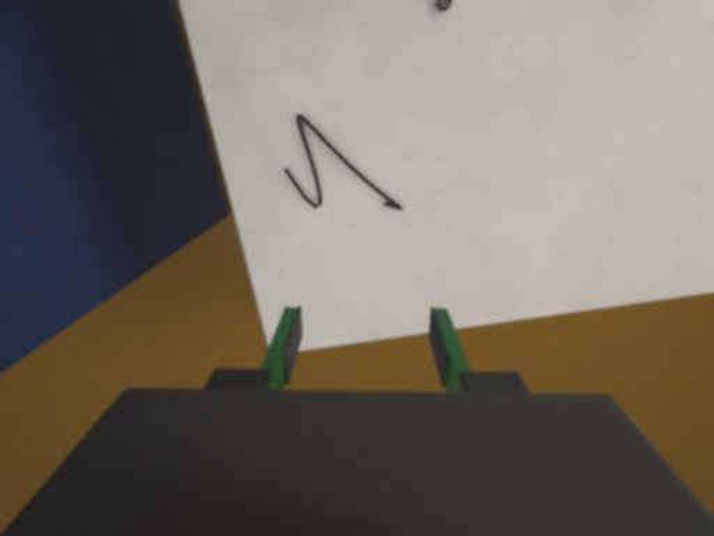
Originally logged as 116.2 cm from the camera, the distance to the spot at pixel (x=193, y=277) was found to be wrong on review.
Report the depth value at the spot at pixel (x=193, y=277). 136.3 cm
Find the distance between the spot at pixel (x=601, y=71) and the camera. 31.5 cm
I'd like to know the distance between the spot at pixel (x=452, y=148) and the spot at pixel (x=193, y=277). 119.5 cm
